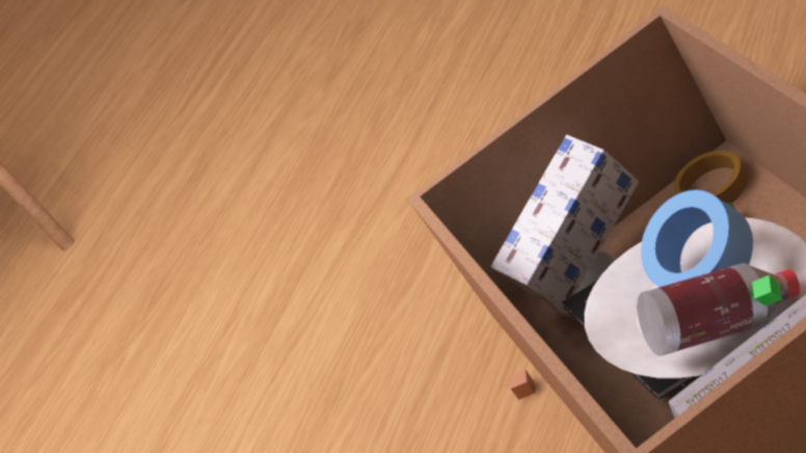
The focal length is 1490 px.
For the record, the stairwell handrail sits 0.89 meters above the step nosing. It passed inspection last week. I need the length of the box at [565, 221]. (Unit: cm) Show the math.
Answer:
Depth ≈ 176.4 cm
Endpoints: (527, 290), (606, 151)
Apparent size = √((606 - 527)² + (290 - 151)²) = 160 px
Actual size = depth × apparent size / focal length = 176.4 × 160 / 1490 = 18.9 cm
